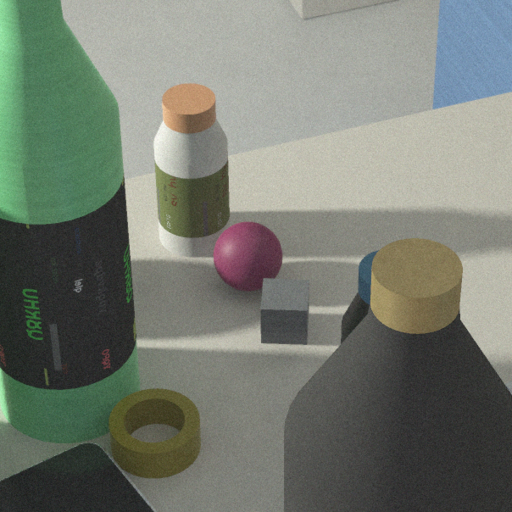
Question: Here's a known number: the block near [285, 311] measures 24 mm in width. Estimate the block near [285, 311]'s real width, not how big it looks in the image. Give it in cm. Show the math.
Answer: Actual size = 2.4 cm (your figure)
So the width is 2.4 cm.
